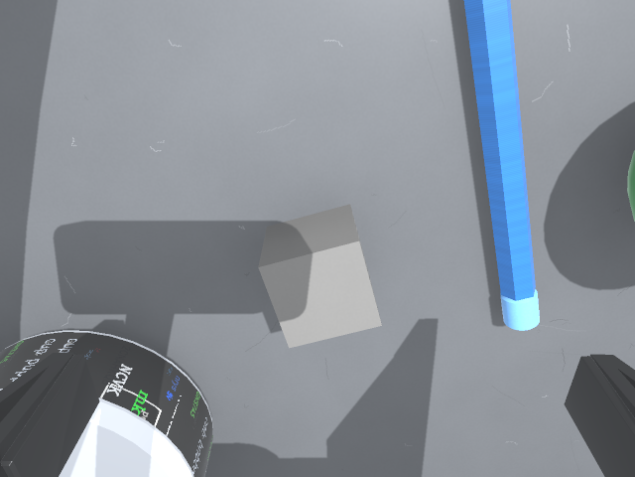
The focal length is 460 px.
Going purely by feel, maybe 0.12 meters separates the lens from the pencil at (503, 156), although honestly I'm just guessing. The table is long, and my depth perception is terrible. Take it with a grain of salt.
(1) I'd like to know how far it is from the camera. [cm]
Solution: 12.2 centimetres
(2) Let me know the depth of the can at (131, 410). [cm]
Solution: 13.1 centimetres
